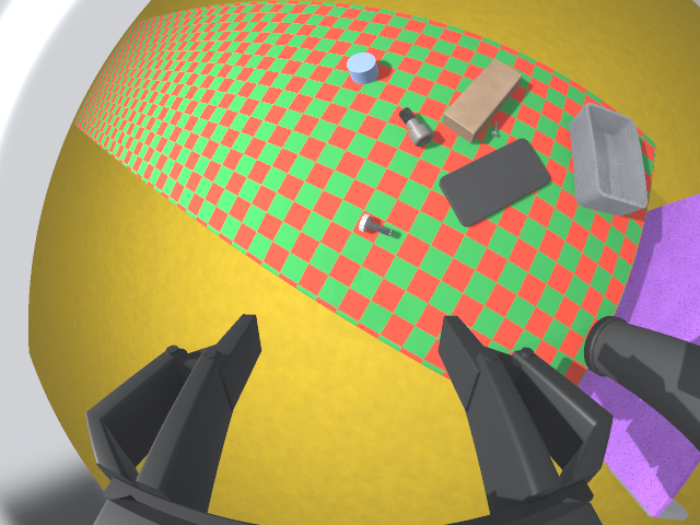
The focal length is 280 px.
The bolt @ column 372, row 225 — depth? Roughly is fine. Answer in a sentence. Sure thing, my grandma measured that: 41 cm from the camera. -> Relative to the camera, the bolt @ column 372, row 225 sits at a depth of 41 cm.
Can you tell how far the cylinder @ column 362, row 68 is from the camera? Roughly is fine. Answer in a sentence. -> The depth of the cylinder @ column 362, row 68 is 41 cm.
